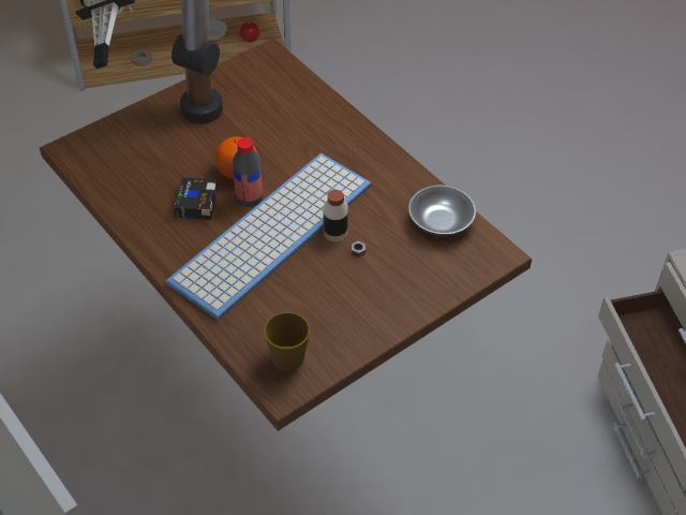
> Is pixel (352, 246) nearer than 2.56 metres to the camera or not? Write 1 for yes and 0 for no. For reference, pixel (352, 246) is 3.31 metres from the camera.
0
